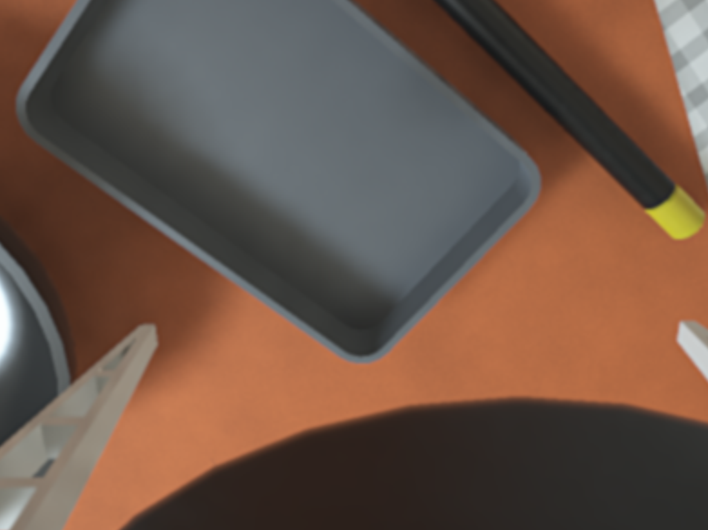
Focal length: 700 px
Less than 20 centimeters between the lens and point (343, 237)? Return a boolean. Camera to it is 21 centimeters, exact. False
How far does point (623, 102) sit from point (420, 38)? 6.1 centimeters
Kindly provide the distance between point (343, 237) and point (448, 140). 4.3 centimeters
